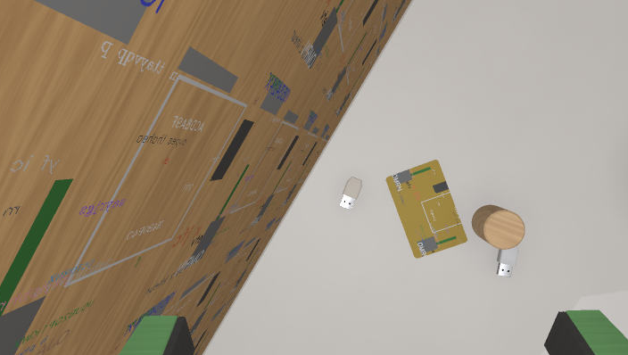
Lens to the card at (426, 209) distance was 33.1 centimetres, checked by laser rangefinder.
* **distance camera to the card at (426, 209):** 33.1 centimetres.
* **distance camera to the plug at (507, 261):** 31.8 centimetres.
